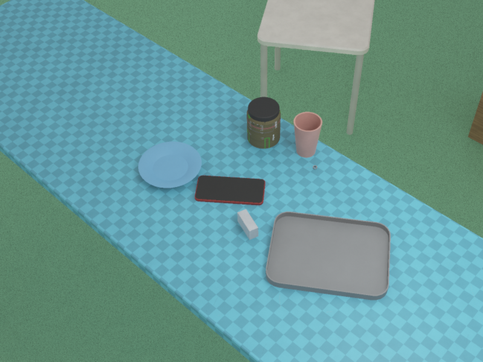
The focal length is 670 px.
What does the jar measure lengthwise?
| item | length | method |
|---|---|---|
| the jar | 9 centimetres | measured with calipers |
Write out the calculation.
Real size = 9.0 cm, as given
Answer: 9.0 cm
